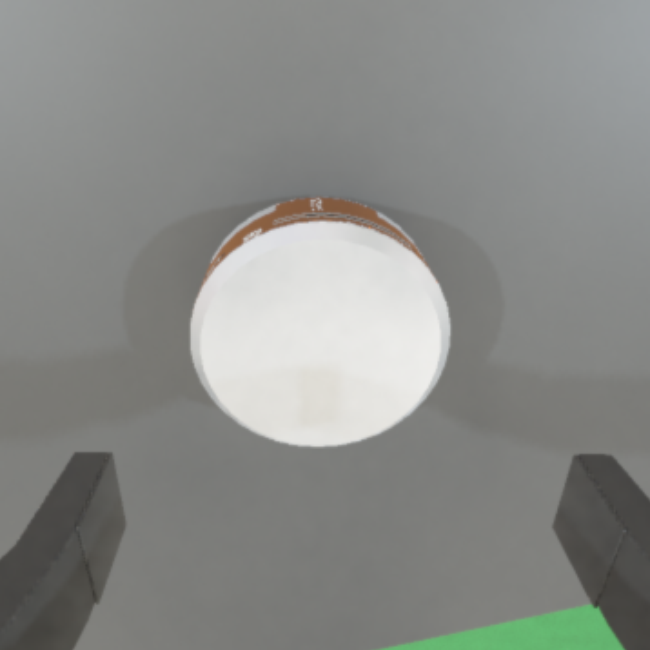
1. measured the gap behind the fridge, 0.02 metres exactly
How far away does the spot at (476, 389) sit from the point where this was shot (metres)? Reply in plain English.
Estimated at 0.228 metres.
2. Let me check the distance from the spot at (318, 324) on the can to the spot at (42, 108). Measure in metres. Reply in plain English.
0.113 metres
